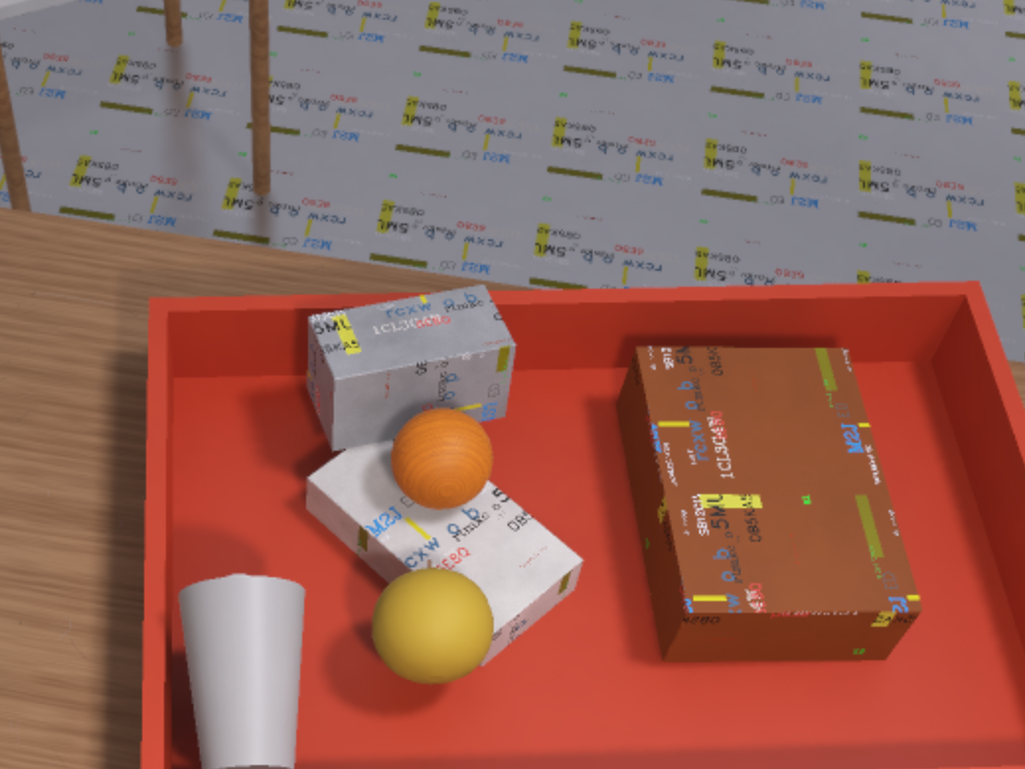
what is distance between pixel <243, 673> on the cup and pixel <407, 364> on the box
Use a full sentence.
The vector from pixel <243, 673> on the cup to pixel <407, 364> on the box has a length of 25.5 cm.
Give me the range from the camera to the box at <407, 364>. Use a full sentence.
The camera is separated from the box at <407, 364> by 103.7 cm.
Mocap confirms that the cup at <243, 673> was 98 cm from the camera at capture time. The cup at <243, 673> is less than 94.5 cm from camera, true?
No.
